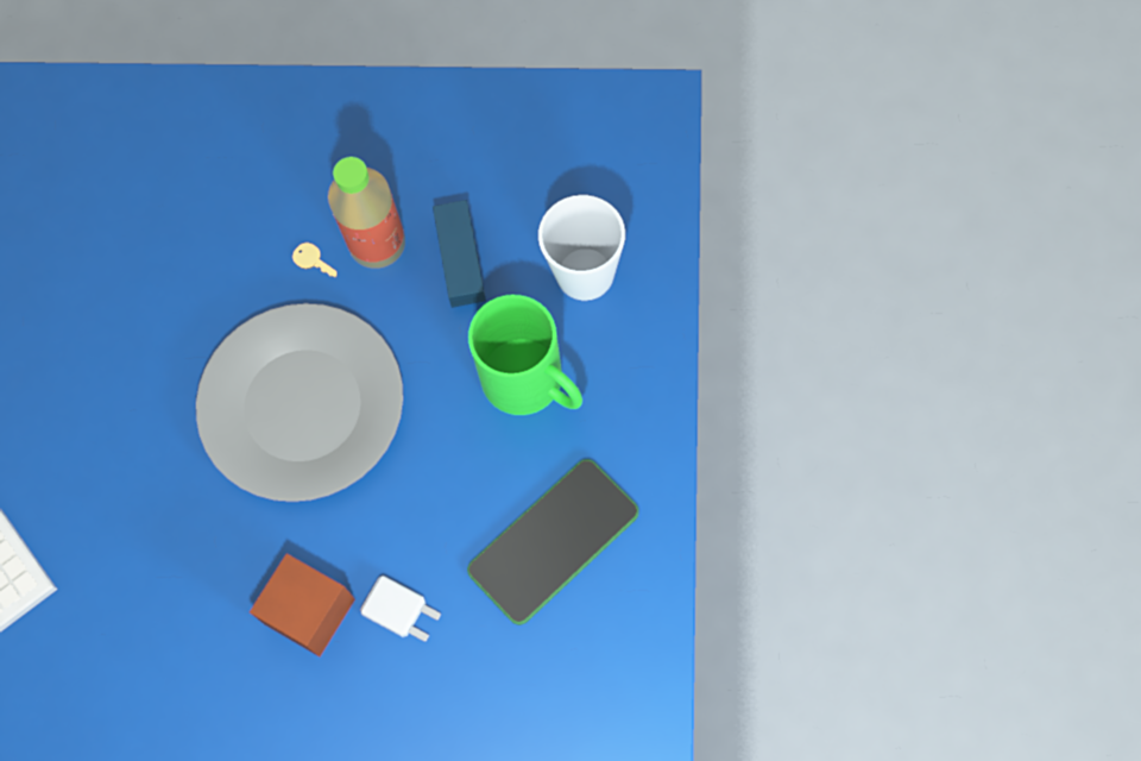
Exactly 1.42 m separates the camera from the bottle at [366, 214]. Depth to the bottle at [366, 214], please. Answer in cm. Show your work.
Distance = 142.0 cm (from the question)
So the depth is 142.0 cm.
